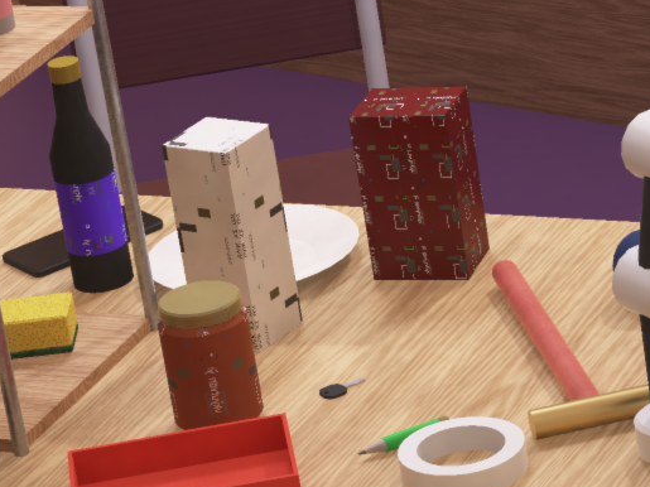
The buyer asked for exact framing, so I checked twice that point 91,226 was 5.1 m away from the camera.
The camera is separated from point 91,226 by 5.1 m.
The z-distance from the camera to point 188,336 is 4.62 m.
